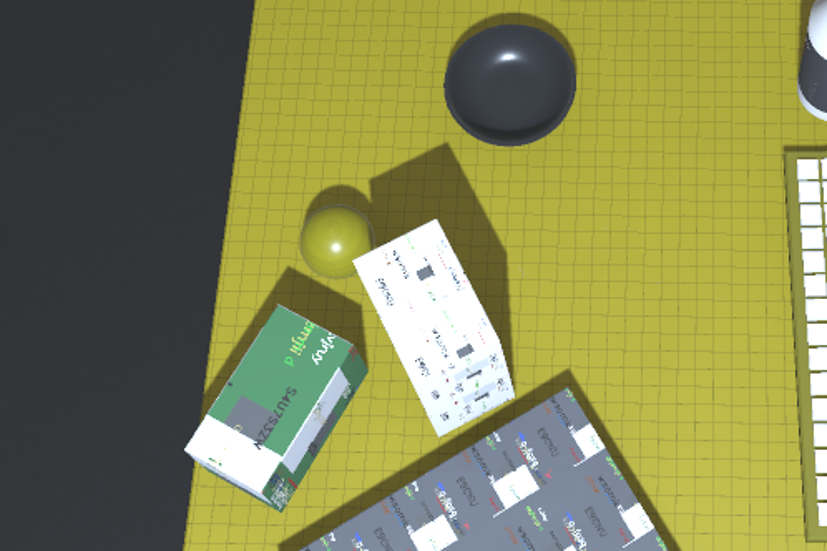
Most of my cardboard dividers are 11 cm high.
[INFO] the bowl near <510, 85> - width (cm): 10
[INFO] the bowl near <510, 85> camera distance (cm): 140
